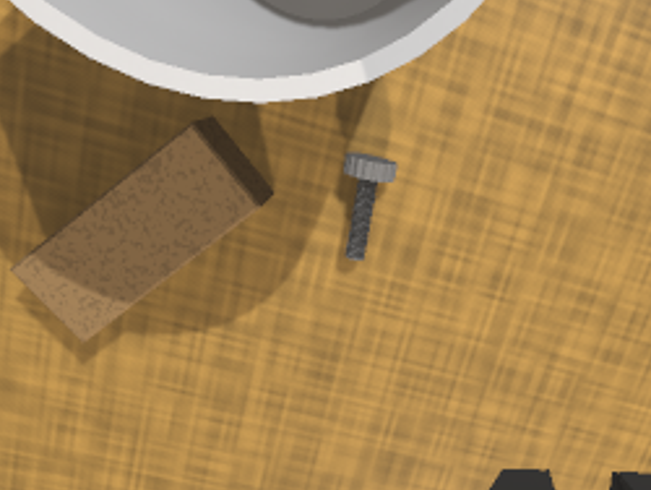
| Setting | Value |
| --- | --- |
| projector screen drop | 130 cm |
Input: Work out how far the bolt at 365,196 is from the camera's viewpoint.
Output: Close to 19.9 cm.
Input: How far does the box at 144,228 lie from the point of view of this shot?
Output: About 19.3 cm.
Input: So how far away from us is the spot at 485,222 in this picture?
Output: Approximately 20.7 cm.
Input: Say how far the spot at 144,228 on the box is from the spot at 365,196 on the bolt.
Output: Roughly 5.8 cm in a straight line.
